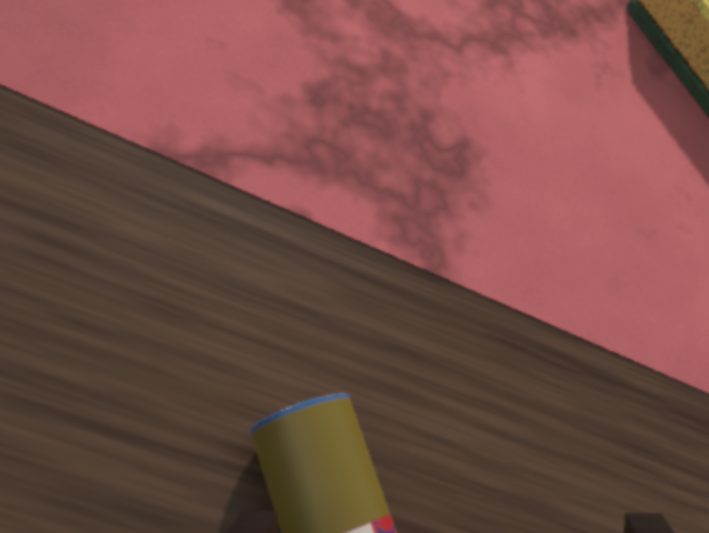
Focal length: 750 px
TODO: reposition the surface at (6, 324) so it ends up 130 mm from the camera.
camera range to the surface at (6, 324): 160 mm
